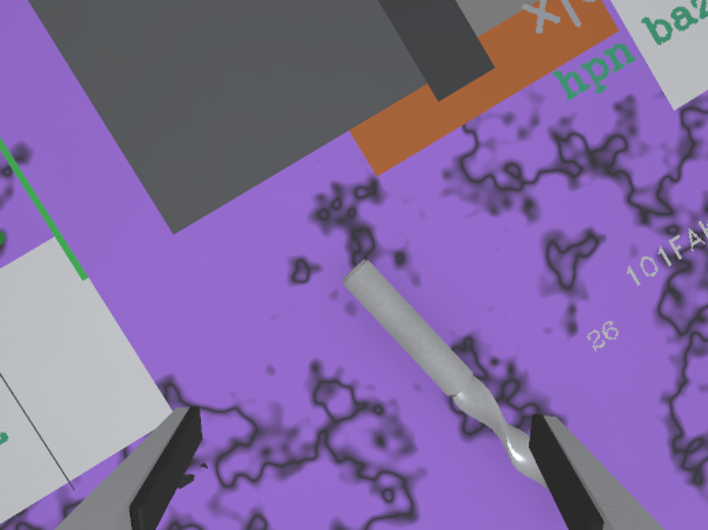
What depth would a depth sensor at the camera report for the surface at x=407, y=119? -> ~0.167m
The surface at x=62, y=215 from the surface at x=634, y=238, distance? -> ~0.173m
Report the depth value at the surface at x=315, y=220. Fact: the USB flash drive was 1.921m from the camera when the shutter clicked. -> ~0.164m
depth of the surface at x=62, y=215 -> ~0.158m
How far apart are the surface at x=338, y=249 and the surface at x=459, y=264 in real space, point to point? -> ~0.037m
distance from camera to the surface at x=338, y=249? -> ~0.164m
